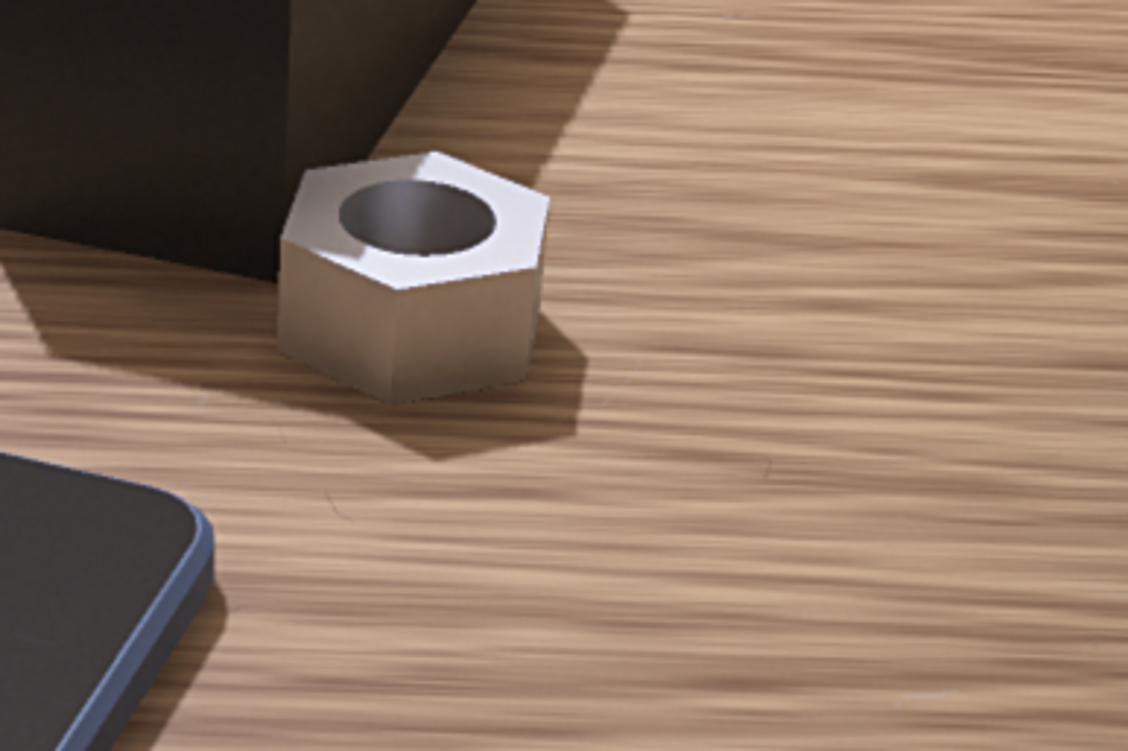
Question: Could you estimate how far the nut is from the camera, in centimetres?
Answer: Approximately 33.9 centimetres.

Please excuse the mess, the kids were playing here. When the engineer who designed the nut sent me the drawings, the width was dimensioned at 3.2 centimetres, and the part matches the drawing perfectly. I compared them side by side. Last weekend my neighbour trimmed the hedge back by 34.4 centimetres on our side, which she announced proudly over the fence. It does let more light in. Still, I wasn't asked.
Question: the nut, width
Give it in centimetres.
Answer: 3.2 centimetres.

